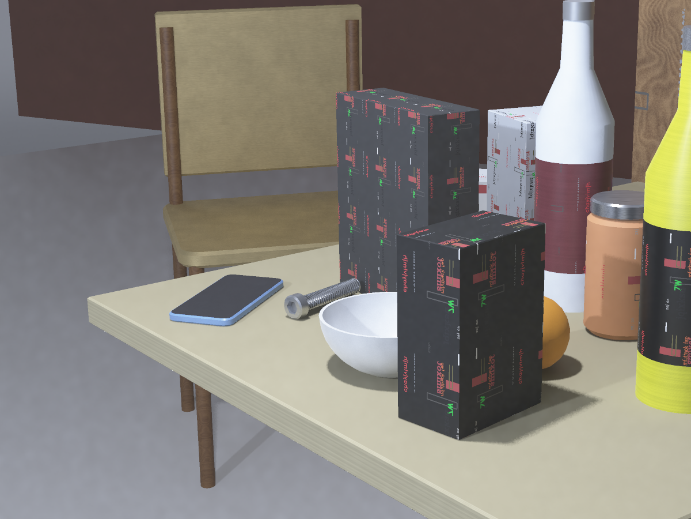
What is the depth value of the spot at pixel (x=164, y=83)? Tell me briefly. Around 2.545 m.
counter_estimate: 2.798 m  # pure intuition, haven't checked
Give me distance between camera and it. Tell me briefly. It's about 2.545 m away.
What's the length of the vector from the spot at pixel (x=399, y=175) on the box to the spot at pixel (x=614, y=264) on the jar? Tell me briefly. Looks like 0.223 m.
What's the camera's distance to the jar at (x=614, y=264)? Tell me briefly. Depth: 1.154 m.
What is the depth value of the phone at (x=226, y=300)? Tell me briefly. It's about 1.29 m away.
